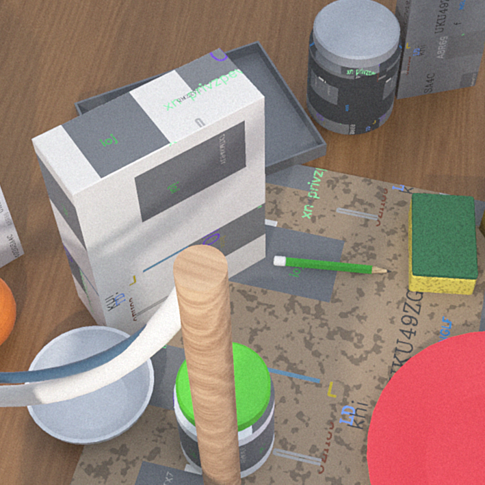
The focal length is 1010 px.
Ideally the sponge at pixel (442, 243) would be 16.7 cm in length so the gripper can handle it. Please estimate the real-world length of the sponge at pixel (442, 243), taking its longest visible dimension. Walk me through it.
Depth ≈ 88.6 cm
Edges: (443, 194), (443, 293)
Apparent size = 293 - 194 = 99 px
Actual size = depth · apparent size / focal length = 88.6 · 99 / 1010 = 8.7 cm
